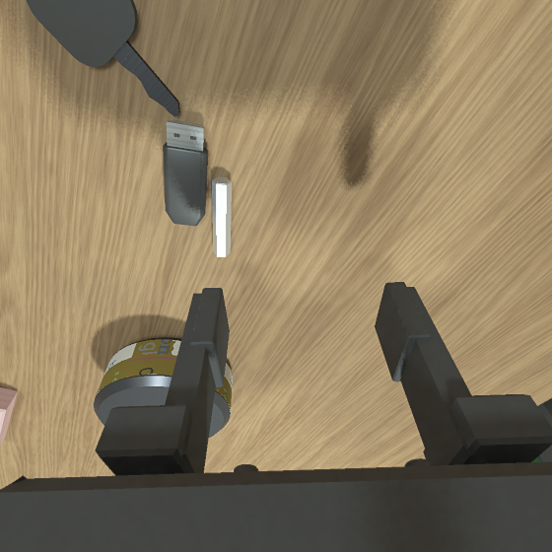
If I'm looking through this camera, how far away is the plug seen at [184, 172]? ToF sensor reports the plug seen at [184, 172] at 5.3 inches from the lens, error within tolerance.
5.3 inches.
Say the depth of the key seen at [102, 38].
Around 4.3 inches.
